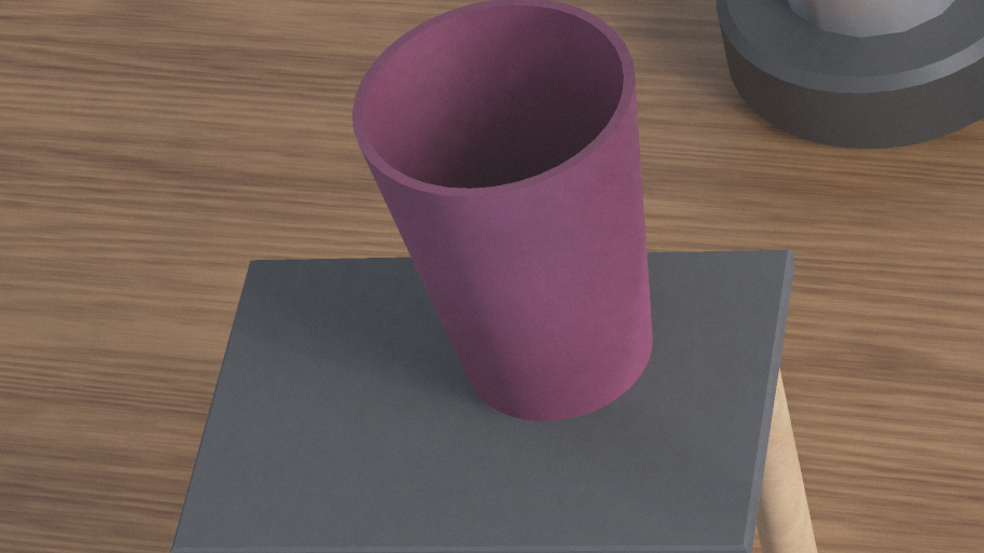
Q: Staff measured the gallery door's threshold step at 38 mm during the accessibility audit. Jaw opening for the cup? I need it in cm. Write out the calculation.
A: Distance from the camera ≈ 112.4 cm
Endpoints: (413, 261), (639, 155)
Span in pixels = √((639 − 413)² + (261 − 155)²) = 250 px
Focal length ≈ 4180 px
Real span = distance from the camera × span in pixels / focal length = 112.4 × 250 / 4180 = 6.7 cm
